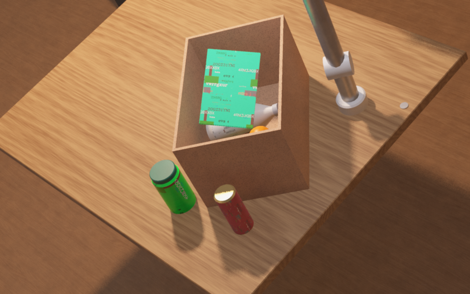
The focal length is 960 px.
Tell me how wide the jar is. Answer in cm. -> 7
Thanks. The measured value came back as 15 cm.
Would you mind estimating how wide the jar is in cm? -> 15
